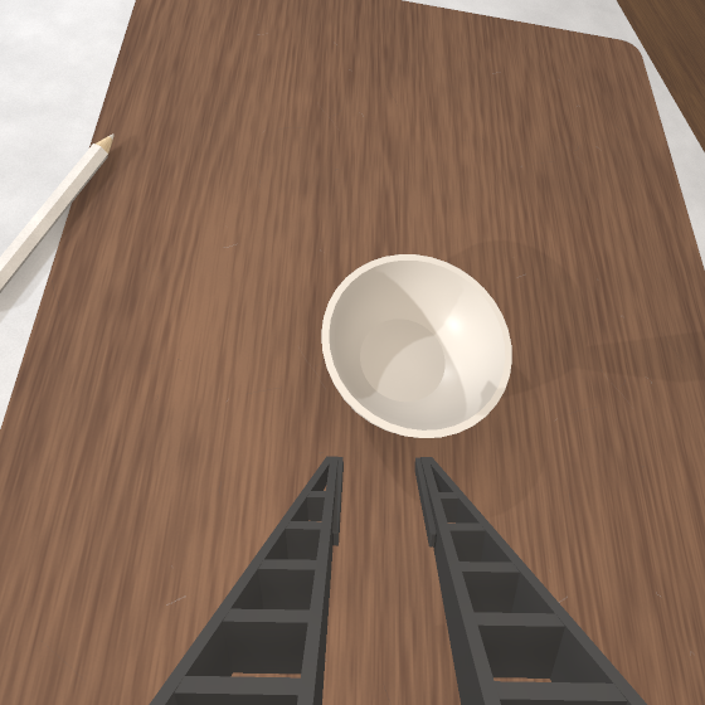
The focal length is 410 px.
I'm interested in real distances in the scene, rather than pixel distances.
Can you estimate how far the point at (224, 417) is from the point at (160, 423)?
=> 26 mm
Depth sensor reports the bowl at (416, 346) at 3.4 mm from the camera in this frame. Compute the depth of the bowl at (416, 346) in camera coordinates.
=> It looks closer to 194 mm, so I'd double-check that 3.4 mm.
